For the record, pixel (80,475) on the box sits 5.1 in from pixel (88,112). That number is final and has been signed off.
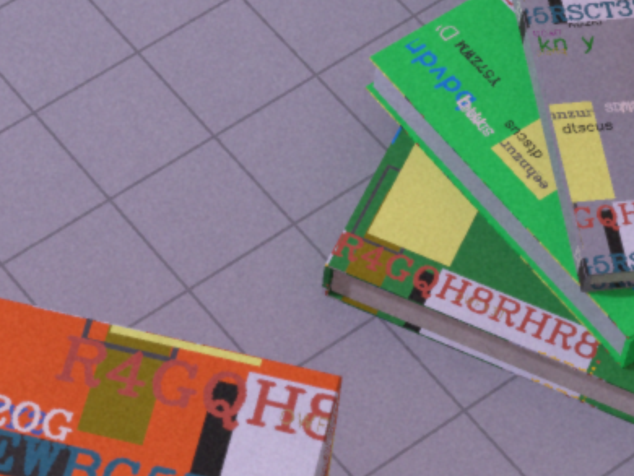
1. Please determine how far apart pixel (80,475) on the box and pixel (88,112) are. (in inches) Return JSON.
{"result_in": 5.1}
